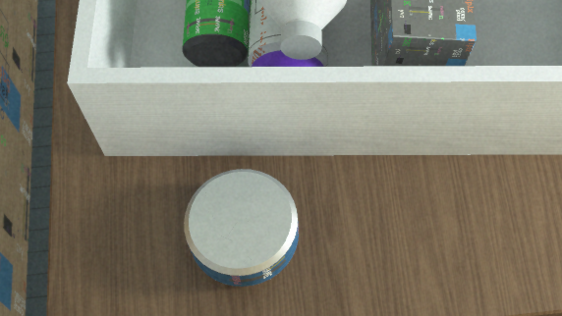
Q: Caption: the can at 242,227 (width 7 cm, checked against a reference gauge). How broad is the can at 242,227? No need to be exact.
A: 7 cm
